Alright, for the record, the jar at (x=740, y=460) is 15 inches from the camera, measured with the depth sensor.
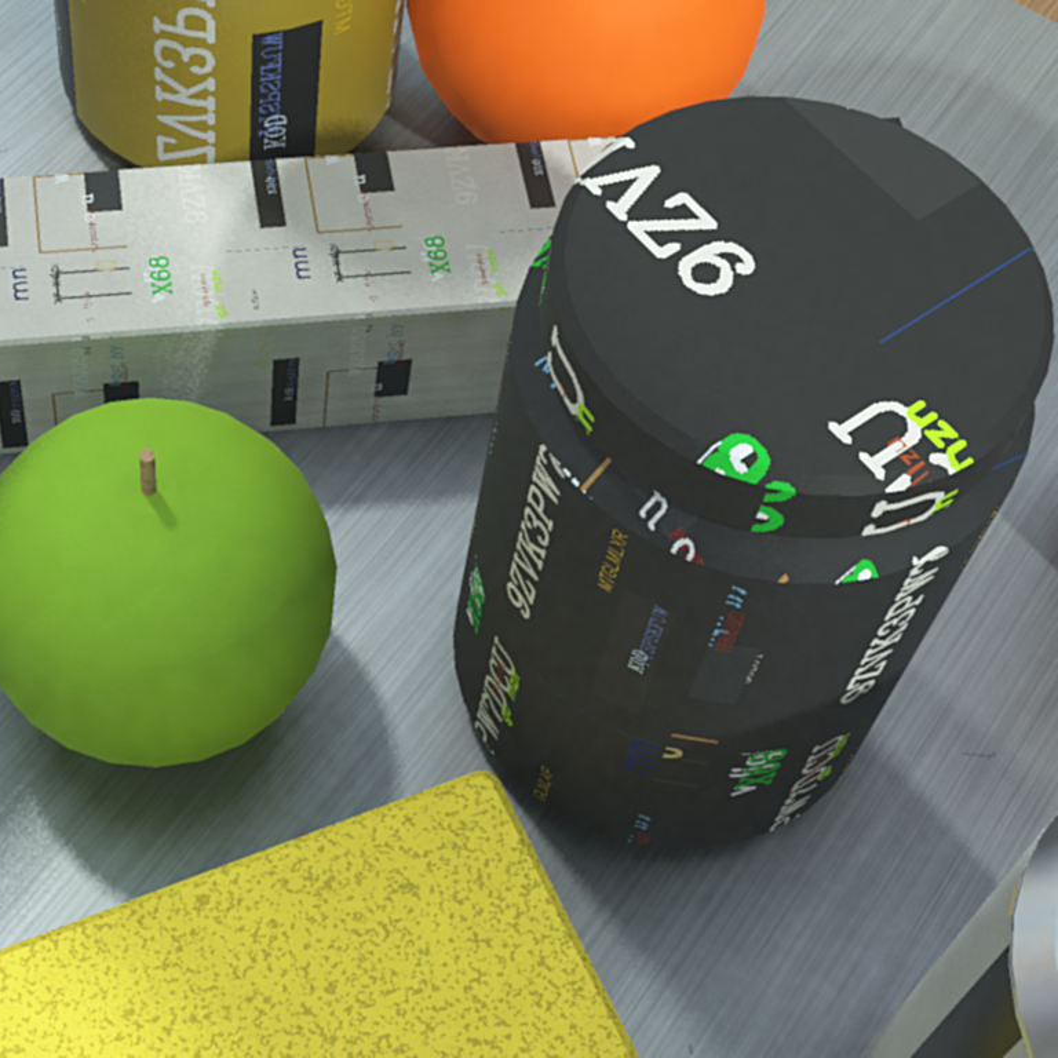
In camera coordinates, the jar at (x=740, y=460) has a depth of 15 inches.
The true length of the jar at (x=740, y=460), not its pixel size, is 7 inches.
